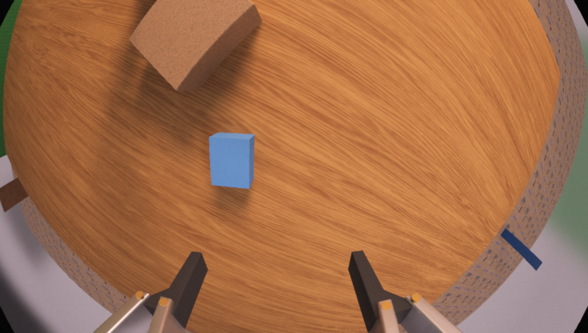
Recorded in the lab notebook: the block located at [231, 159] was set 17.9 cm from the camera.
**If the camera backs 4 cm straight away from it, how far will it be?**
21.9 cm.

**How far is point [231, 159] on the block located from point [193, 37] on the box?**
~11.4 cm.

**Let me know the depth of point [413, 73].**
~17.2 cm.

